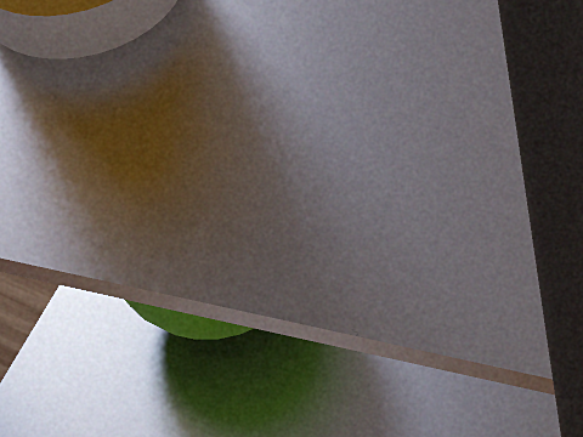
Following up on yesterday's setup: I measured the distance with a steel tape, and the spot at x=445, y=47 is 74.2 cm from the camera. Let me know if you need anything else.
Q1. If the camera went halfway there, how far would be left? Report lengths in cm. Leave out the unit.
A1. 37.1

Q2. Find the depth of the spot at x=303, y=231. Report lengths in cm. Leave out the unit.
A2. 70.1

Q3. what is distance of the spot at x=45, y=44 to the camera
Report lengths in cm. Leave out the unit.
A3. 76.4

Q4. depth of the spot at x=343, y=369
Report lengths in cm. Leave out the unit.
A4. 90.7

